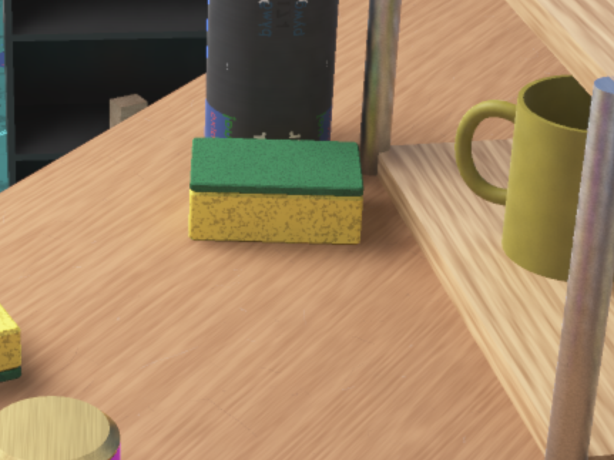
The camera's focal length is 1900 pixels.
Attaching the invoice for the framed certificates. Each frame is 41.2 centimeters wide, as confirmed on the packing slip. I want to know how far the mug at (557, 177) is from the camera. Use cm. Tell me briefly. Approximately 105 centimeters.
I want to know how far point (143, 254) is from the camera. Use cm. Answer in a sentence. I'd estimate 111.3 centimeters.
